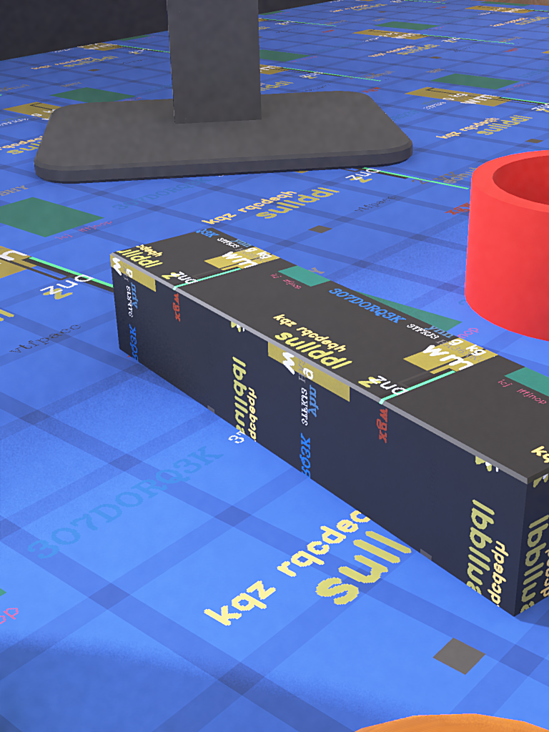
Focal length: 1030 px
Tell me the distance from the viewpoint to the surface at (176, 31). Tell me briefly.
Roughly 62.9cm.
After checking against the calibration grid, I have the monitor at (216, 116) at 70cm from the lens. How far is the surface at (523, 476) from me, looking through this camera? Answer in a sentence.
The depth is 24.1cm.
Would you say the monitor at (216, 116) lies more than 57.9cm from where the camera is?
Yes.
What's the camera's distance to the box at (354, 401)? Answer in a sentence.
It's 28.6cm away.
